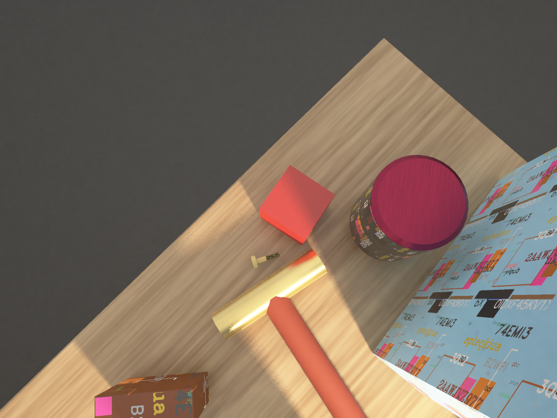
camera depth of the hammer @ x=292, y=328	41.2 cm
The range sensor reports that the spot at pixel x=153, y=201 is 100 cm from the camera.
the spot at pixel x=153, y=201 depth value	100 cm
